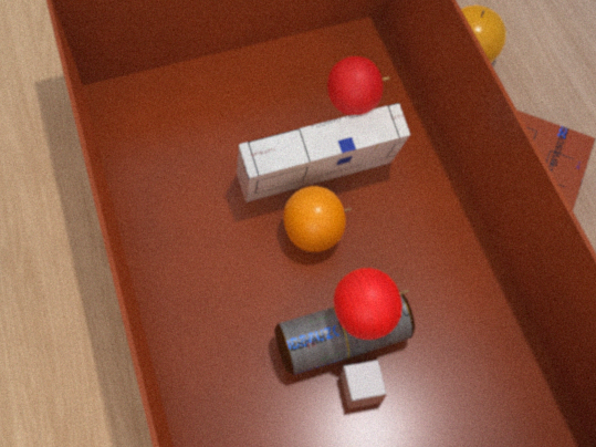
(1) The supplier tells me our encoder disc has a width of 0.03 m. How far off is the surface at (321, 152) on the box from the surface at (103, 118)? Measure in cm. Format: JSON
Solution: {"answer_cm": 28.7}
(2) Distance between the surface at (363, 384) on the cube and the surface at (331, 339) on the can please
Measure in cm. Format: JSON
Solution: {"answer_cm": 5.3}
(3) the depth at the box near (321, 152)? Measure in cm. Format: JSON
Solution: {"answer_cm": 77.6}
